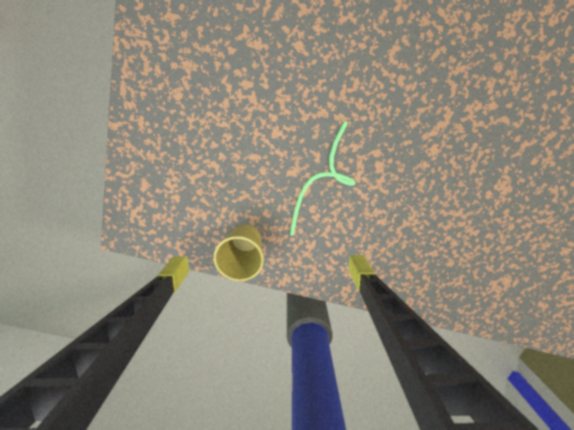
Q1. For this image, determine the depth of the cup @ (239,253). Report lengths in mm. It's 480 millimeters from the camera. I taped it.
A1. 480 millimeters

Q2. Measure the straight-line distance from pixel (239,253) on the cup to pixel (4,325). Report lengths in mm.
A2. approximately 2003 millimeters

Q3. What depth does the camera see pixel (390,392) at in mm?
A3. approximately 1800 millimeters

